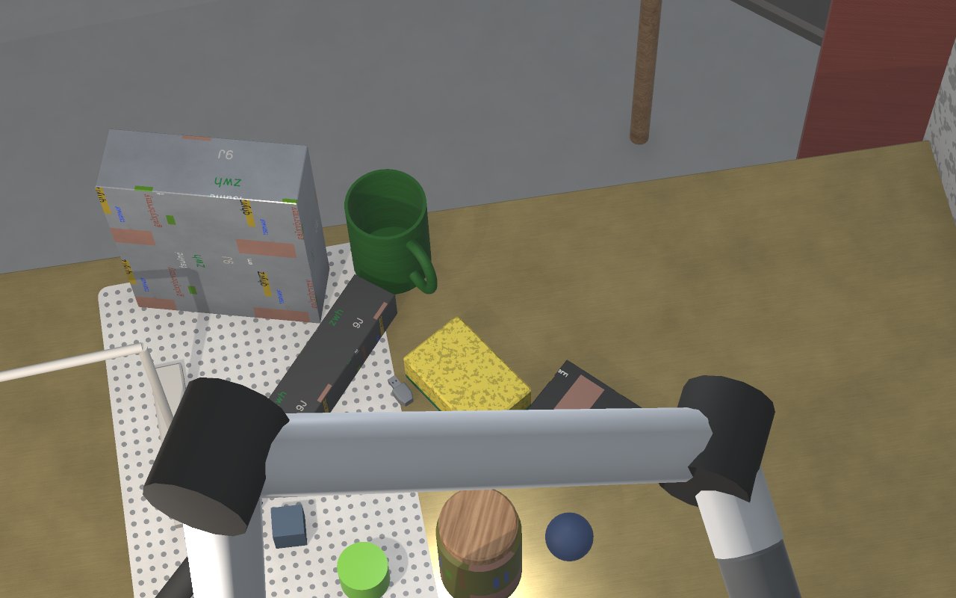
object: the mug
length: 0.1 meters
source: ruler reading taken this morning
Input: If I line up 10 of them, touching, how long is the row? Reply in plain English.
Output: That would be 1 meter.
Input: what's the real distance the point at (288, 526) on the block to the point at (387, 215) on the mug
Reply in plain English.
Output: It comes to 0.27 meters.
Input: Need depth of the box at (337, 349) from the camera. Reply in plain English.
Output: It's 1.5 meters away.
